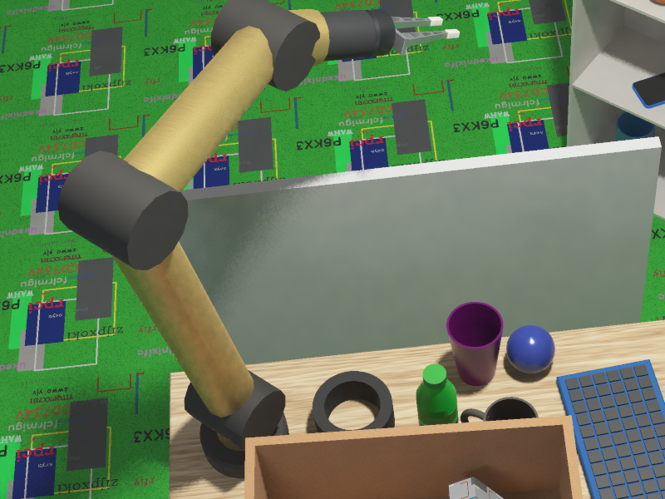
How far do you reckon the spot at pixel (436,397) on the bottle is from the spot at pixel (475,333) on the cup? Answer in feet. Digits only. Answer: 0.6
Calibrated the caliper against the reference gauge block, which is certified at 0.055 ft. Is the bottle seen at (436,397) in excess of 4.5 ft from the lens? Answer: Yes.
